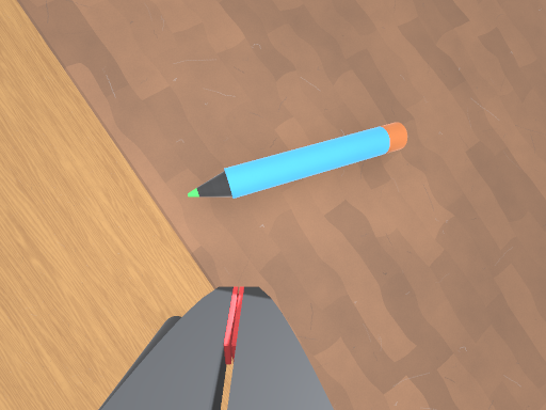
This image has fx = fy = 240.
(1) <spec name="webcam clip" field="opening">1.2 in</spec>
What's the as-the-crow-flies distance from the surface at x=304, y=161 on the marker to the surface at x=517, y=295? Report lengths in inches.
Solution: 7.3 in.
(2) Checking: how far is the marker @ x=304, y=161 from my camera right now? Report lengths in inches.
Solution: 5.6 in.
